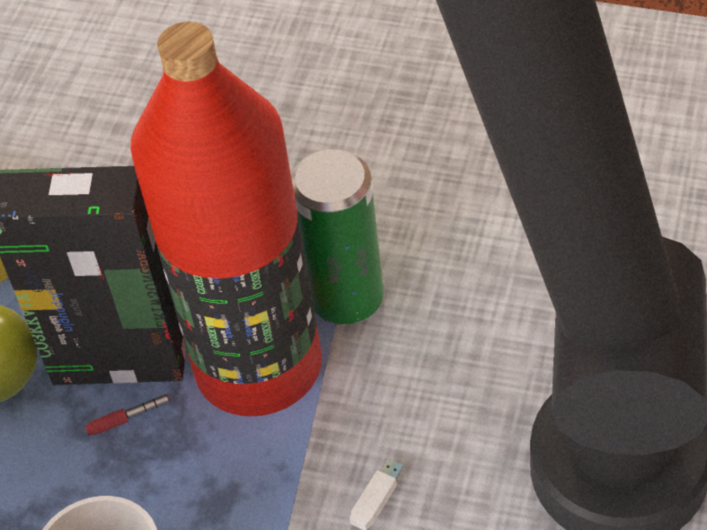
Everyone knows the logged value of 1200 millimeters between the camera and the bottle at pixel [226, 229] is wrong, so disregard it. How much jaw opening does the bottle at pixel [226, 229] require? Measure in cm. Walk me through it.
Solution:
Distance from the camera ≈ 96.0 cm
Edges: (155, 238), (294, 198)
Span in pixels = √((294 - 155)² + (238 - 198)²) = 145 px
Focal length ≈ 1610 px
Real span = distance from the camera × span in pixels / focal length = 96.0 × 145 / 1610 = 8.6 cm
